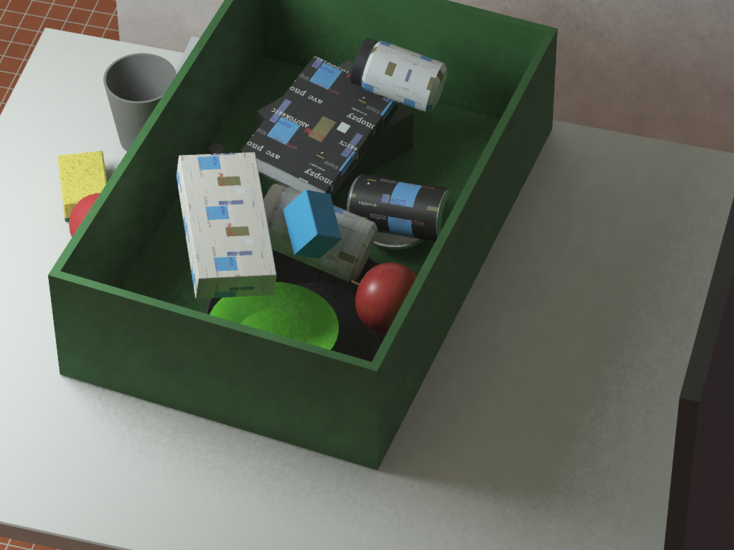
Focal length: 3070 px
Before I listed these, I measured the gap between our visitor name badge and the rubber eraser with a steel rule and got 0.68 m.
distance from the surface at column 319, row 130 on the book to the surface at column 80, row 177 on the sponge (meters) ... 0.3
